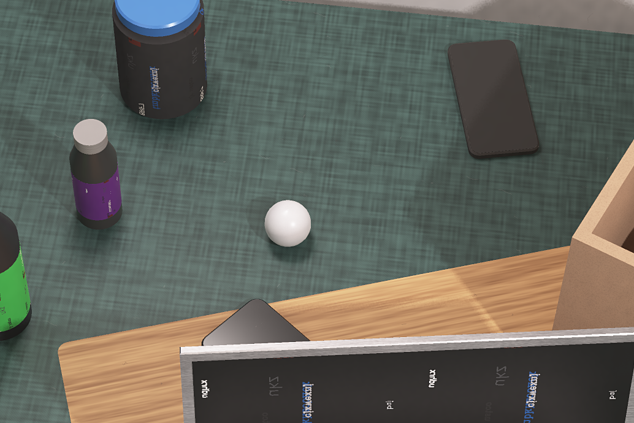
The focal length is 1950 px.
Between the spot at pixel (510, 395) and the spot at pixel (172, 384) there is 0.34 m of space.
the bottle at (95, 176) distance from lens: 1.76 m
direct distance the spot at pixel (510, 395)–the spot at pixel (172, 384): 0.34 m
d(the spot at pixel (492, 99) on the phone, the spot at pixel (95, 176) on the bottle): 0.41 m
